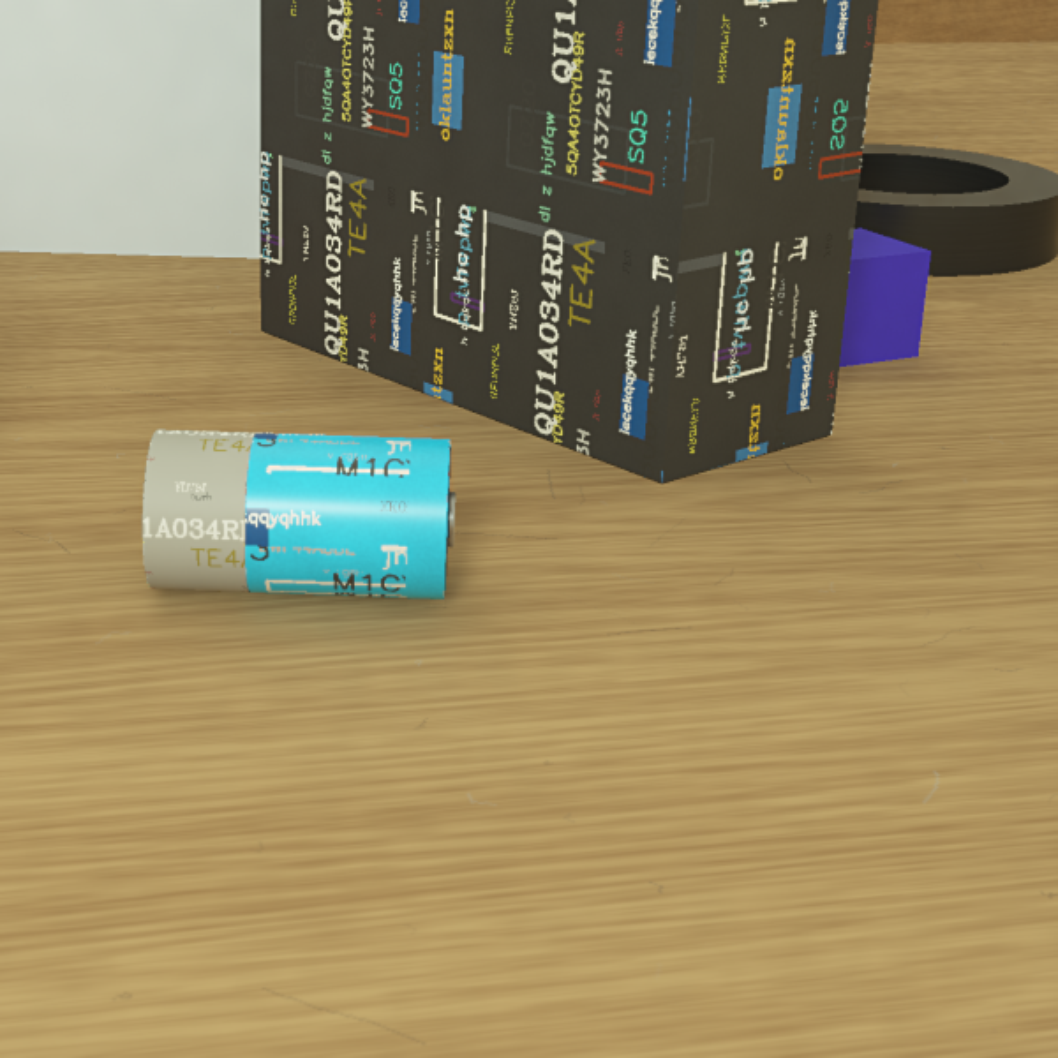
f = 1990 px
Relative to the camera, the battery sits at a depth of 39.4 centimeters.
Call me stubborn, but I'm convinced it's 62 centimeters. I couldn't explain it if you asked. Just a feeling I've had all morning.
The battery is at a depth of 39.4 centimeters.
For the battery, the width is 3.2 centimeters.
